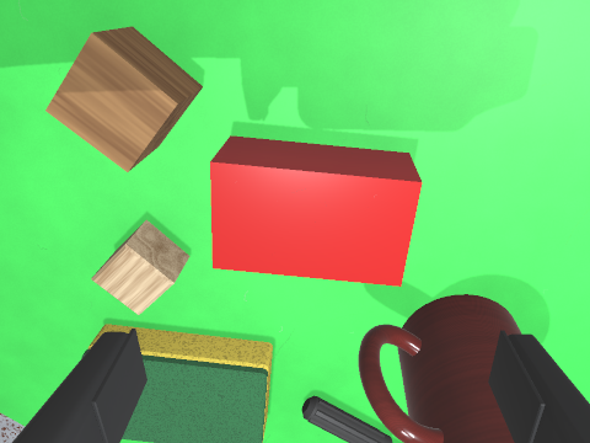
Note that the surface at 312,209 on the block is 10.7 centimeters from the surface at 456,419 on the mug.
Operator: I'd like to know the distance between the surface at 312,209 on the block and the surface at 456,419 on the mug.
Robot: 10.7 centimeters
